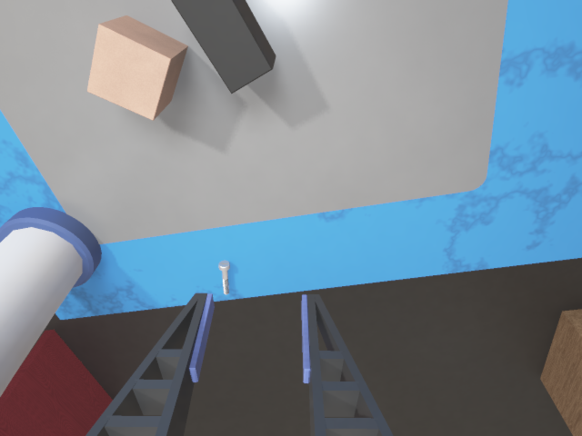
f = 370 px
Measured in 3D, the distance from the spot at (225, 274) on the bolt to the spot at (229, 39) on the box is 23.2 cm.
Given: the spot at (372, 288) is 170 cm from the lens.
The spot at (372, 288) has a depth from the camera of 170 cm.
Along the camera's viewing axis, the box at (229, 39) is 22.5 cm out.
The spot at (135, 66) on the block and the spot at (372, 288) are 159.5 cm apart.
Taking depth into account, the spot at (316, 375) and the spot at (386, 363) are 212.6 cm apart.
